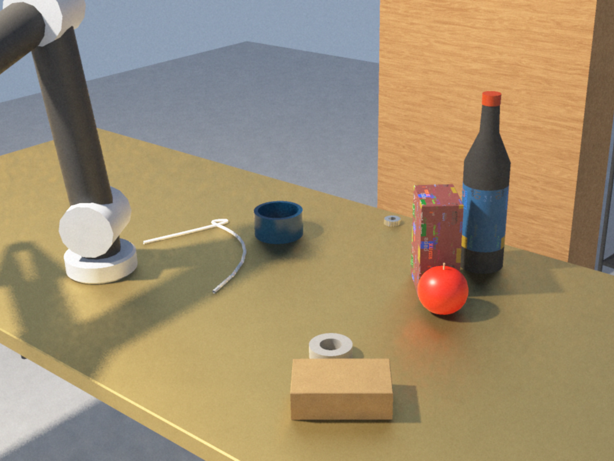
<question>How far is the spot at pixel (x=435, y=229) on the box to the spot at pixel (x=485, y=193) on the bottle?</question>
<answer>5 inches</answer>
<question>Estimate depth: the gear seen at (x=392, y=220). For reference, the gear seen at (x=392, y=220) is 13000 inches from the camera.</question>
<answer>I think there's been a mix-up: it looks like 65.6 inches, not 13000 inches.</answer>
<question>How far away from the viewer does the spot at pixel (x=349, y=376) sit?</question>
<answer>44.6 inches</answer>
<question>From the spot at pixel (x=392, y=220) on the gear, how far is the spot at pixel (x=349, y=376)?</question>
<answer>22.9 inches</answer>
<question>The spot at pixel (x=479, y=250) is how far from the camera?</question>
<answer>57.7 inches</answer>
